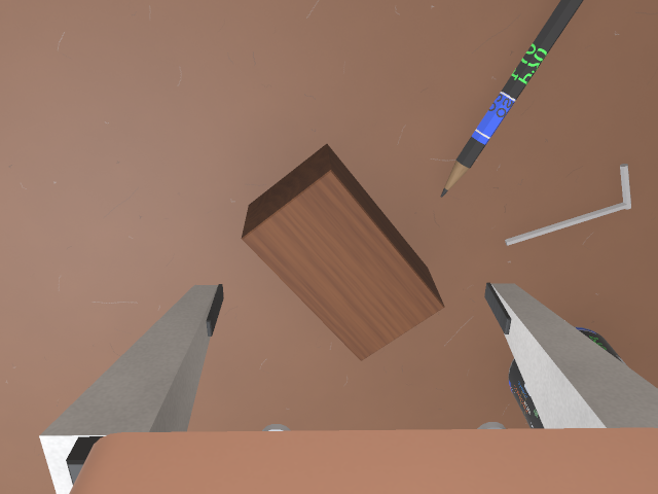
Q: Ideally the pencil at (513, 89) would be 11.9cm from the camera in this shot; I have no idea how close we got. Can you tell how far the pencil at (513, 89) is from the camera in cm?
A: About 25.8cm
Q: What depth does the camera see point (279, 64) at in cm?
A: About 25.6cm
